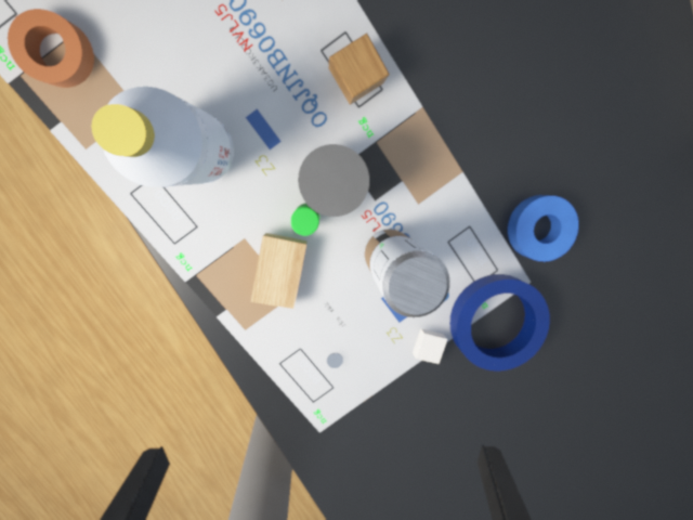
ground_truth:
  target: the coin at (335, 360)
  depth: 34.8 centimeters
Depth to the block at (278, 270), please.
31 centimeters from the camera.
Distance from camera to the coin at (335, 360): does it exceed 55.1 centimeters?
No
